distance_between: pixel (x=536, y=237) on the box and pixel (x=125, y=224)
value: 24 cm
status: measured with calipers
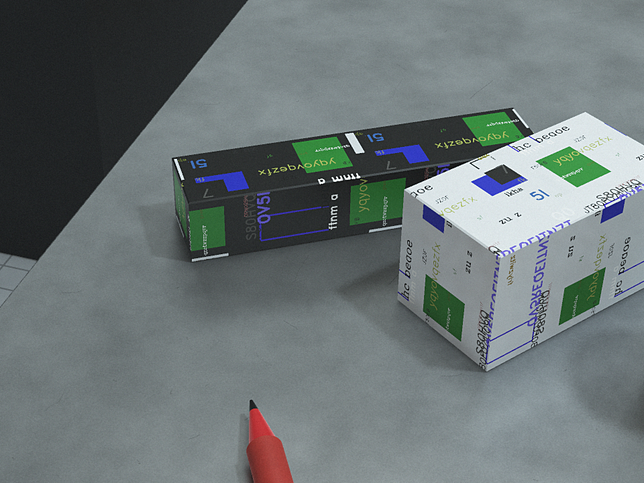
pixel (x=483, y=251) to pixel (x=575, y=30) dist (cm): 36.6
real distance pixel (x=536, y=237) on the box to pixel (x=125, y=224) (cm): 24
